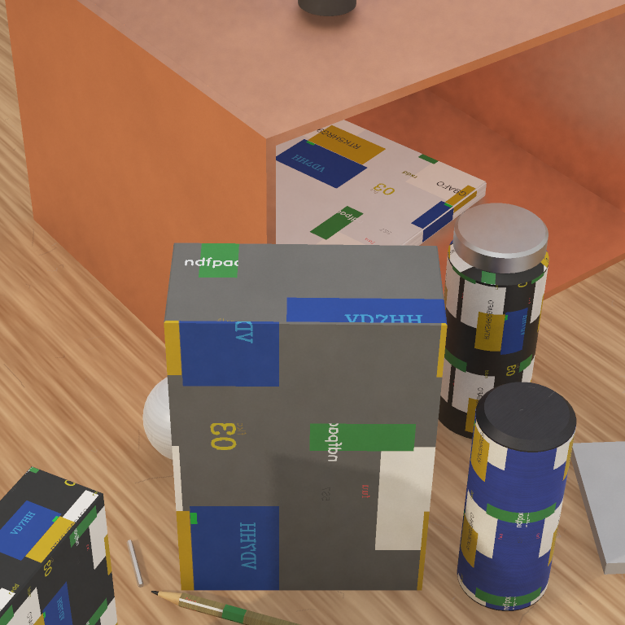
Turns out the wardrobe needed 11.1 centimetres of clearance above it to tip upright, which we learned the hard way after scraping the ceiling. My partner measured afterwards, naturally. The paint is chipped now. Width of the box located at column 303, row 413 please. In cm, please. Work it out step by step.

Distance from the camera: about 72.7 cm
Endpoints: (170, 416), (437, 419)
Span in pixels = sqrt((437 - 170)^2 + (419 - 416)^2) = 267 px
Focal length: about 1410 px
Real span = distance from the camera * span in pixels / focal length = 72.7 * 267 / 1410 = 13.8 cm
